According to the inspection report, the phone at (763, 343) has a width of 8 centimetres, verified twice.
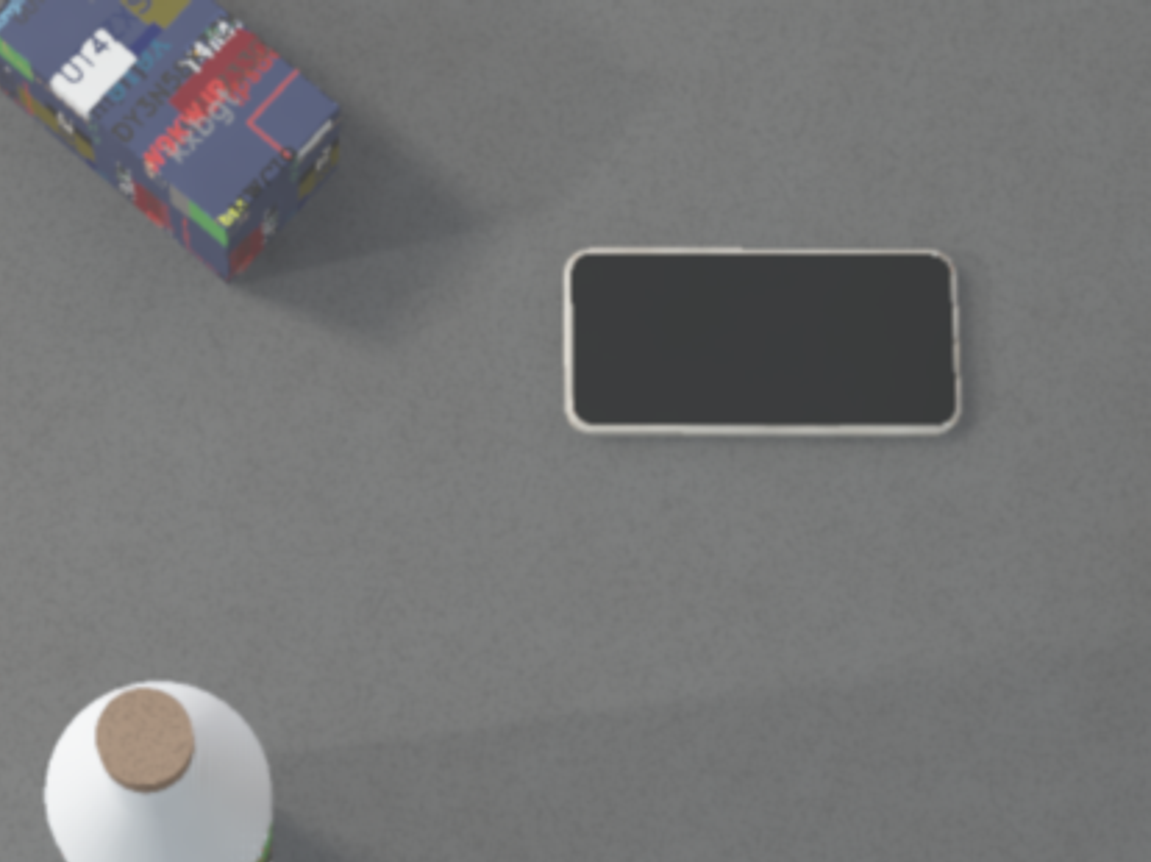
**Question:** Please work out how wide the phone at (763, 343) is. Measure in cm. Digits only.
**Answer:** 8

